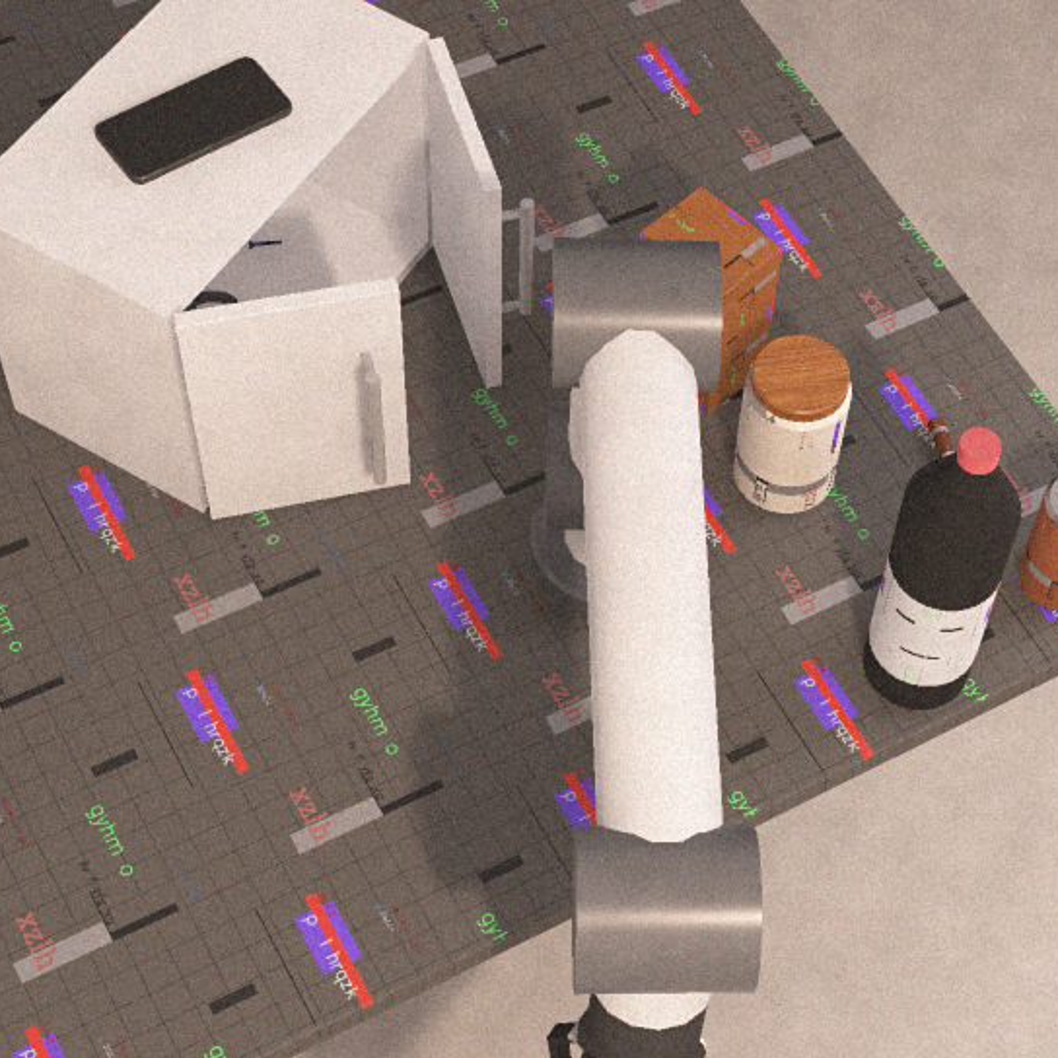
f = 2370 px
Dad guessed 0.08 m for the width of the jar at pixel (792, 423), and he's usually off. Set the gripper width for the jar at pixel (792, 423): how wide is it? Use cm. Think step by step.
Distance from the camera: about 192.0 cm
Opposite edges: (742, 414), (843, 434)
Apparent span = sqrt((843 - 742)^2 + (434 - 414)^2) = 103 px
Physical span = distance from the camera * apparent span / focal length = 192.0 * 103 / 2370 = 8.3 cm
